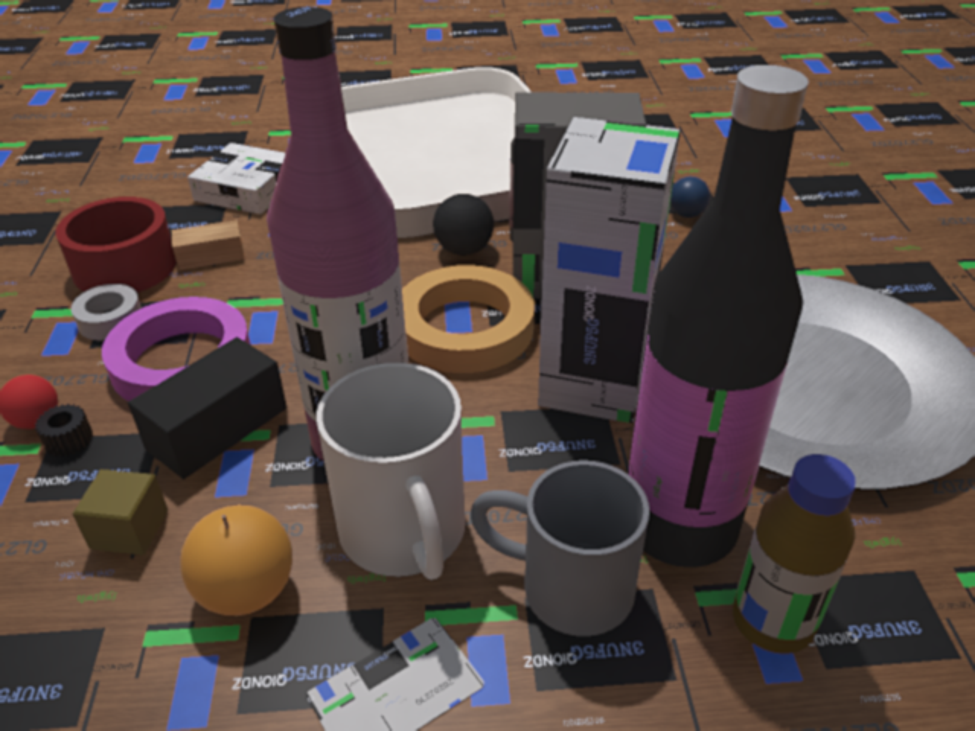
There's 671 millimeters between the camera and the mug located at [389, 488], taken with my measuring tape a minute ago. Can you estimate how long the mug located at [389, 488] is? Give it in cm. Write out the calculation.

Depth ≈ 67.1 cm (your figure)
Endpoints: (387, 364), (395, 574)
Span in the image = √((395 - 387)² + (574 - 364)²) = 210 px
Focal length ≈ 880 px
True span = depth · span in the image / focal length = 67.1 · 210 / 880 = 16.0 cm
